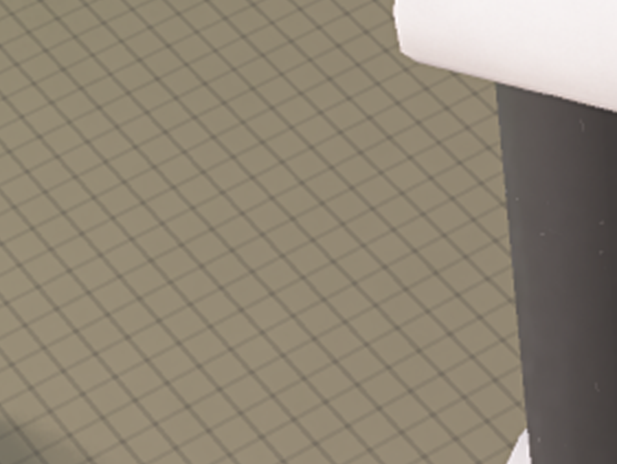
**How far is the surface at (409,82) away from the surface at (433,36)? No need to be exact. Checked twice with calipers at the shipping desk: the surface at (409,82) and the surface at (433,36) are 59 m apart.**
About 59 centimeters, going by the photo. Is 59 m a typo?

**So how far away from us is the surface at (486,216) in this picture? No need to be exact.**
131 centimeters

